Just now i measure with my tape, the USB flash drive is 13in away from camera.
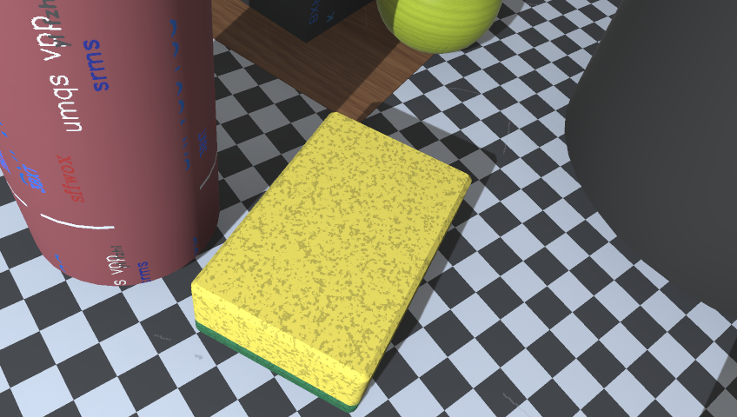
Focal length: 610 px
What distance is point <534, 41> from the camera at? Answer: 14.6in.
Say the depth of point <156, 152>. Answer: 7in.
